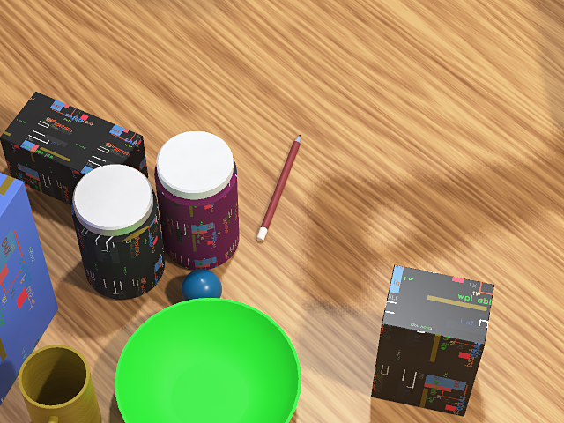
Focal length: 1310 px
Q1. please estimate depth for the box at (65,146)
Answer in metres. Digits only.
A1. 1.39

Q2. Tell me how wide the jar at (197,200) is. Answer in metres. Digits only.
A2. 0.08

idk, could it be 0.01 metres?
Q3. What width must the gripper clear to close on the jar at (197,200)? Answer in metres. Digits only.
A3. 0.08

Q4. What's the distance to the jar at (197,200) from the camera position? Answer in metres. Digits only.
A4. 1.29

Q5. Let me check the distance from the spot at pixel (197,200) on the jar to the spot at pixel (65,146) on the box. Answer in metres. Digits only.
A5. 0.19

